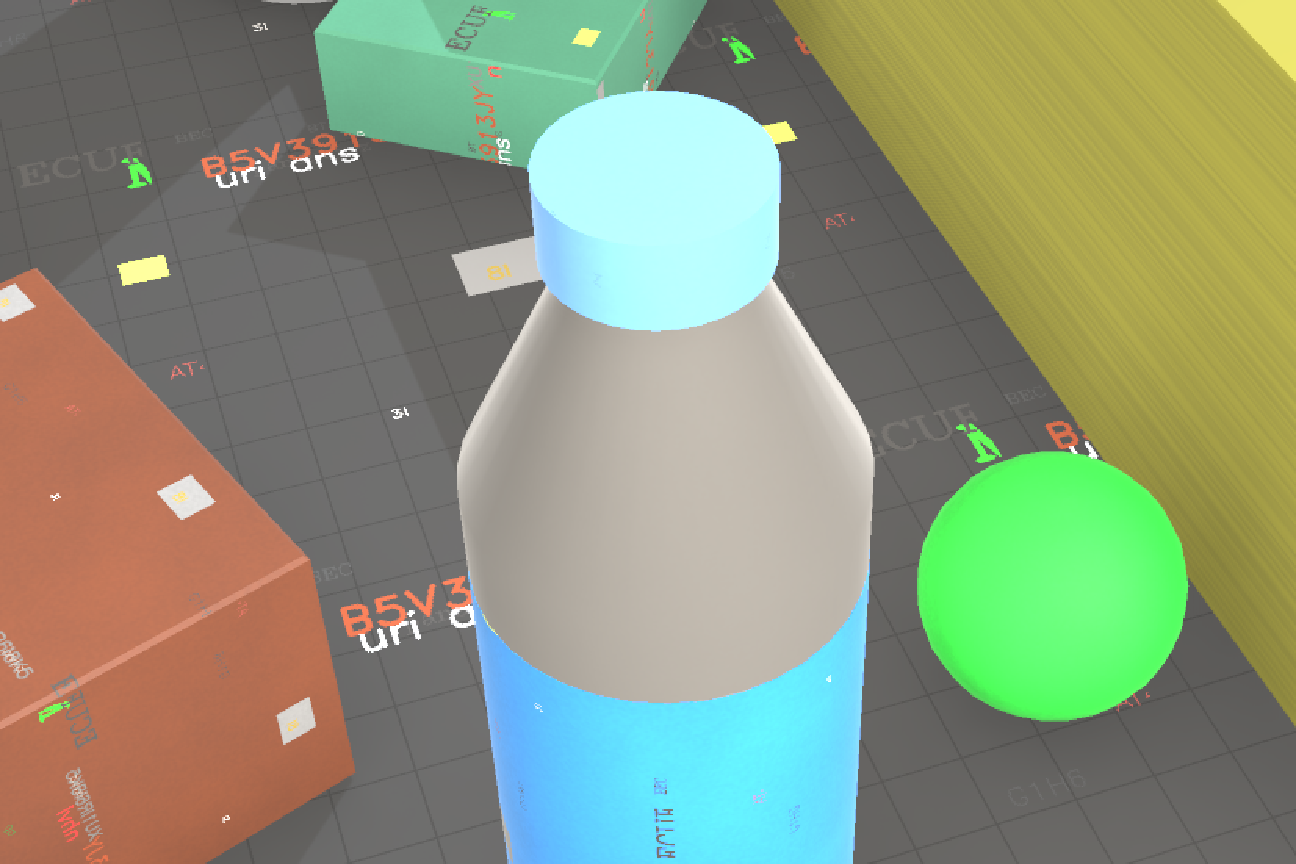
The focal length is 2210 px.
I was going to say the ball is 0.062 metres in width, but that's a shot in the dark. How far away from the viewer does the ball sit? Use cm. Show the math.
True size ≈ 4.8 cm
Endpoints: (918, 586), (1187, 586)
Apparent size = 1187 - 918 = 269 px
Distance from the camera = focal length × true size / apparent size = 2210 × 4.8 / 269 = 39.4 cm
